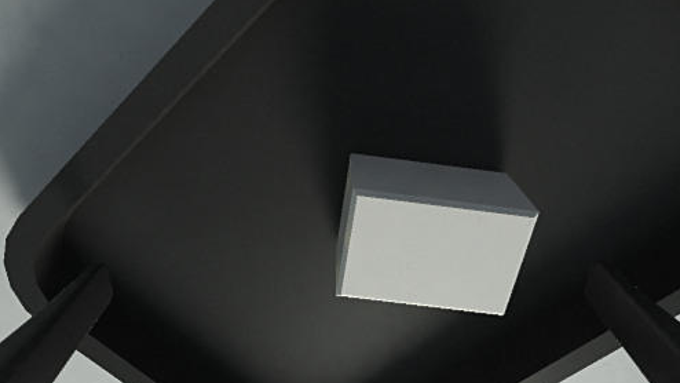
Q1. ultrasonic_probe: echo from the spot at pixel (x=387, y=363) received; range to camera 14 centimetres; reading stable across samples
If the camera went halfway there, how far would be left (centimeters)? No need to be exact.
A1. 7 centimetres

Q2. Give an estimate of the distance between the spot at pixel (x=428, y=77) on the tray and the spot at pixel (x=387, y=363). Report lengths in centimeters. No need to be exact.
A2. 8 centimetres

